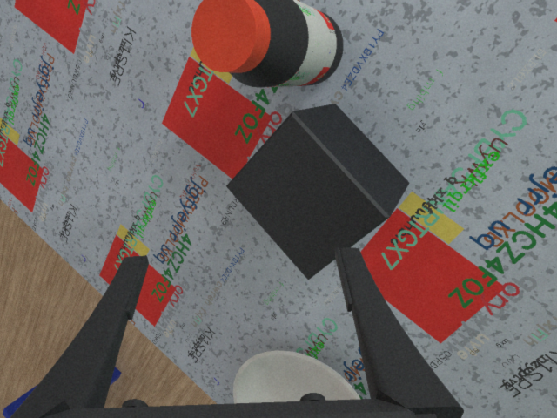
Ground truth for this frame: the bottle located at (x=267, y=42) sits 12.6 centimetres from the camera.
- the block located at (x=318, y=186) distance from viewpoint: 14.7 centimetres
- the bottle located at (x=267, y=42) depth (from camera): 12.6 centimetres
